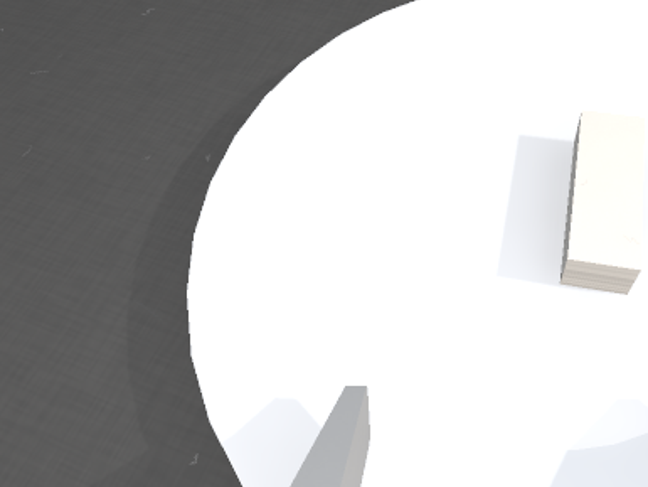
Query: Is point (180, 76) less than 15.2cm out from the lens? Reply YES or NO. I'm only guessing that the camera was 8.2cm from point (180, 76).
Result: NO
